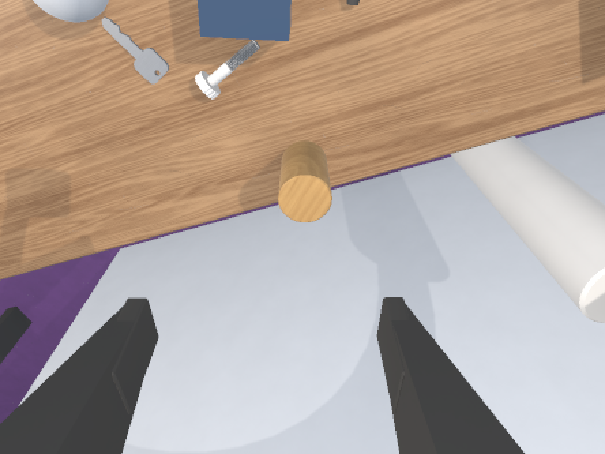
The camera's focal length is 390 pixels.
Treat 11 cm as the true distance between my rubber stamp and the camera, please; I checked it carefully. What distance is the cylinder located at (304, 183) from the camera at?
26.1 cm, roughly.
